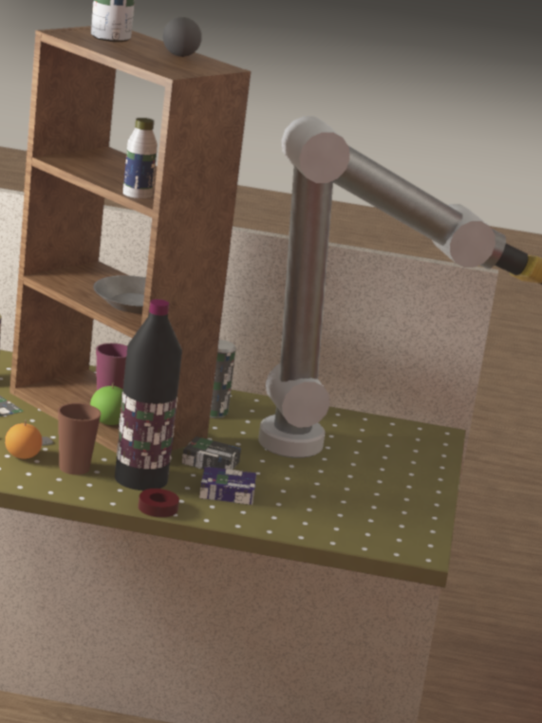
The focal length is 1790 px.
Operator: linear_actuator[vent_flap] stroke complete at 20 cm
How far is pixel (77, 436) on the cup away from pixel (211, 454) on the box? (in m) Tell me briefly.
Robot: approx 0.24 metres
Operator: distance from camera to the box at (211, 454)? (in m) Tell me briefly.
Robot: It's 3 metres away.
